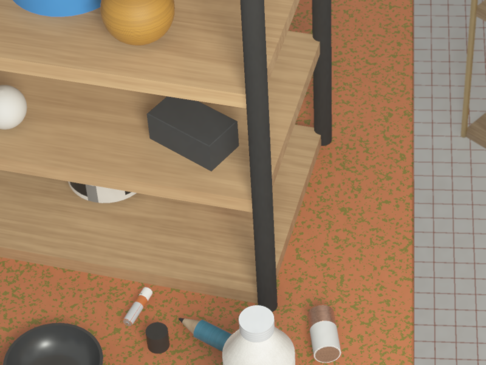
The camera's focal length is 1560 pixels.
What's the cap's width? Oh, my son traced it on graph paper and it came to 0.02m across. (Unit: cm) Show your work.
Real size ≈ 2.0 cm (your figure)
So the width is 2.0 cm.
